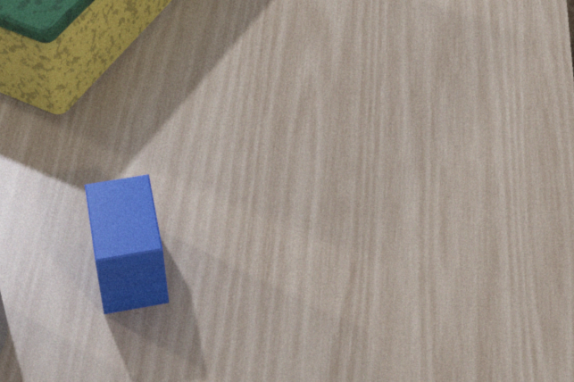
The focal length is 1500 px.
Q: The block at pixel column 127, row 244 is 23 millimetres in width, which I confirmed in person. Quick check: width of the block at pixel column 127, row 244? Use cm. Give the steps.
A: Real span = 2.3 cm (as stated)
There's nothing to calculate: the width is 2.3 cm.
